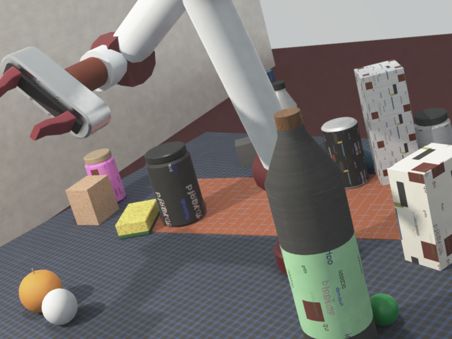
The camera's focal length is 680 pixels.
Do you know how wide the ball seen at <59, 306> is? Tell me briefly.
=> About 5.5 cm.
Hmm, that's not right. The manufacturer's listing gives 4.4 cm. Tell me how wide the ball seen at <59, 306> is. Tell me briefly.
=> 4.4 cm wide.
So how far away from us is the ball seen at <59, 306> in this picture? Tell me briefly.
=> Depth: 86.2 cm.
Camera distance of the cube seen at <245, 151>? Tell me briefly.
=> Depth: 123.8 cm.
